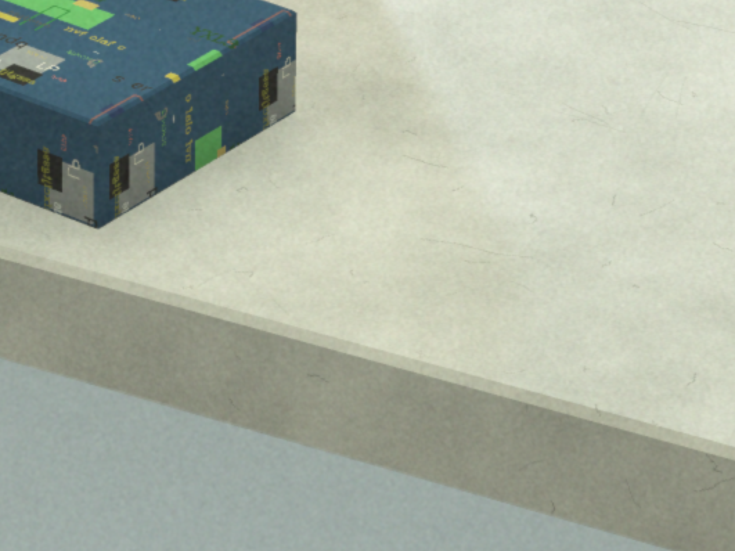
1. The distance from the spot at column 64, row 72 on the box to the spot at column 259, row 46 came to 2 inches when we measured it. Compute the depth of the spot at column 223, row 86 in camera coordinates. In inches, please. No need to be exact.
The depth is 41 inches.
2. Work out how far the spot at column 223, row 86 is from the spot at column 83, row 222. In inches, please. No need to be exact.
I get 2 inches.
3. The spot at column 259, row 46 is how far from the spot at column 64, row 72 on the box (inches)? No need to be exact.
You said it's 2 inches.
